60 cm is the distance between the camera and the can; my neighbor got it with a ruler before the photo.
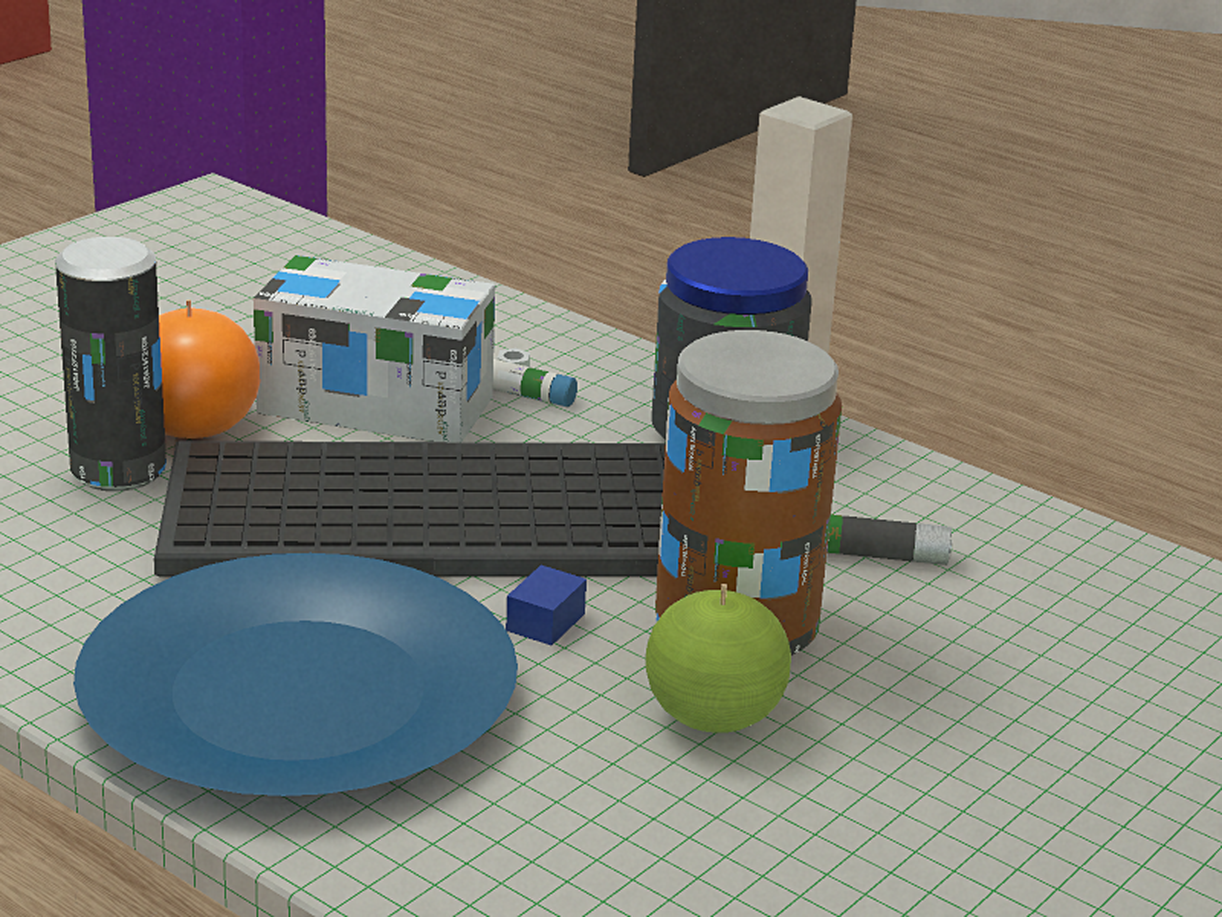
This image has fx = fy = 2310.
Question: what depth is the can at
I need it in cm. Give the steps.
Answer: Depth = 60.0 cm, as given
Answer: 60.0 cm
